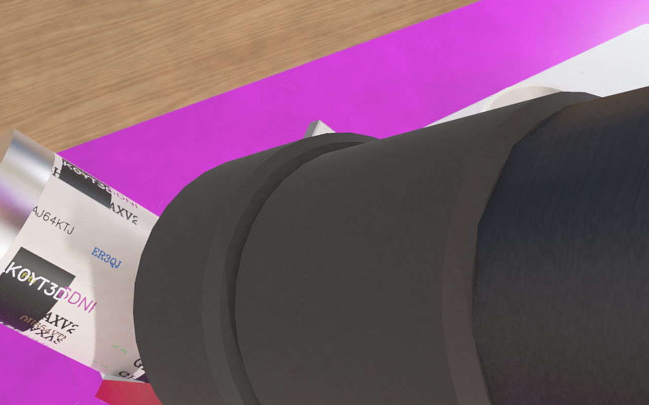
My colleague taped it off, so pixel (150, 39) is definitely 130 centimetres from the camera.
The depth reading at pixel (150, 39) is 130 centimetres.
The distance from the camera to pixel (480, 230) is 8.6 centimetres.
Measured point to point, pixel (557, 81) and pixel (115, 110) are 88.8 centimetres apart.
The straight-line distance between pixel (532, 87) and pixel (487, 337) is 33.6 centimetres.
